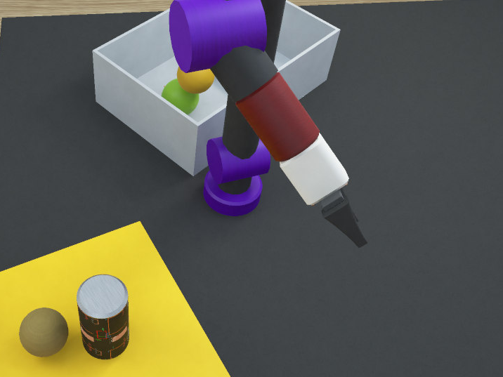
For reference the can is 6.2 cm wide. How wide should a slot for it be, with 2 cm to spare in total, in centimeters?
That would be 8.2 cm.

